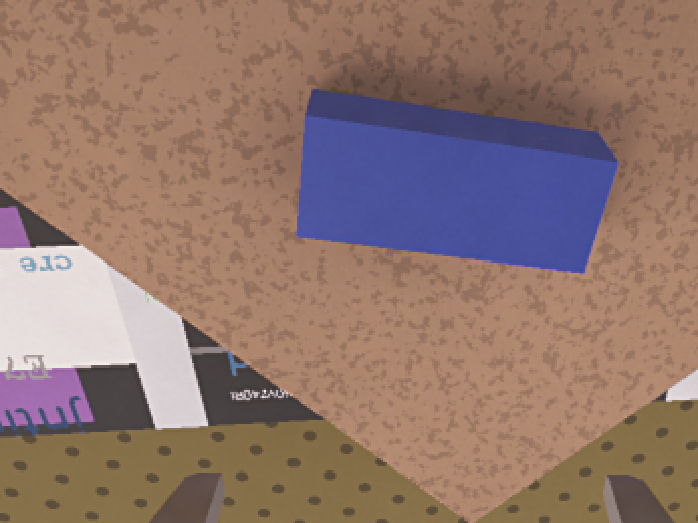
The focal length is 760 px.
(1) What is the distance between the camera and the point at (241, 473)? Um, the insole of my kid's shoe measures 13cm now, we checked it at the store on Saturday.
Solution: 30.1cm
